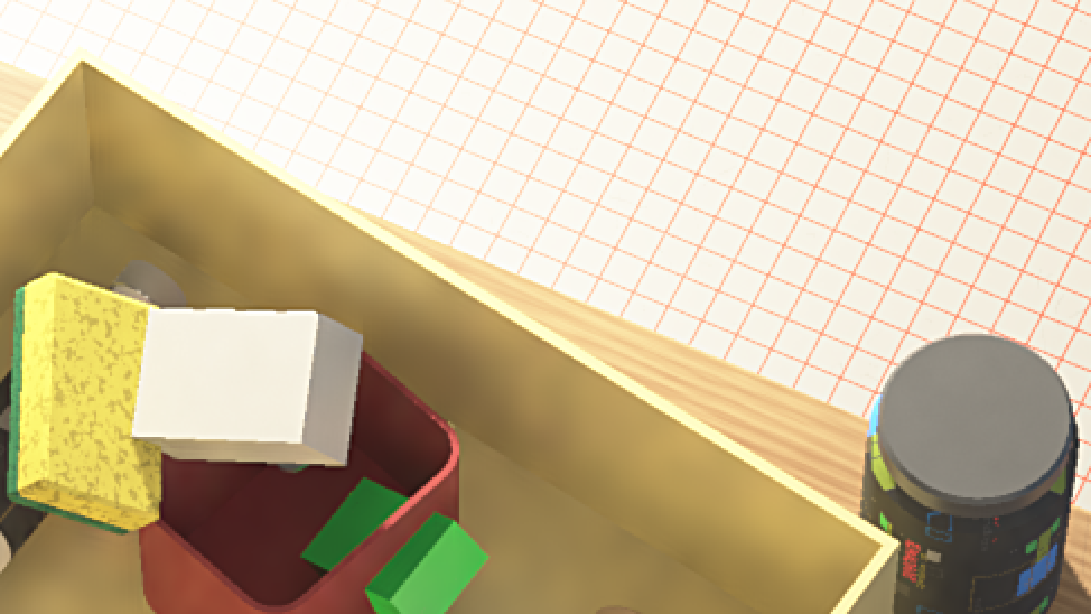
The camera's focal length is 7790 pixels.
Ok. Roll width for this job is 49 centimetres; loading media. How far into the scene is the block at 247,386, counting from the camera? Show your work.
Physical size ≈ 5.9 cm
Edge pixels: (244, 461), (250, 313)
Size in the image = √((250 − 244)² + (461 − 313)²) = 148 px
Distance = focal length × physical size / size in the image = 7790 × 5.9 / 148 = 310.5 cm
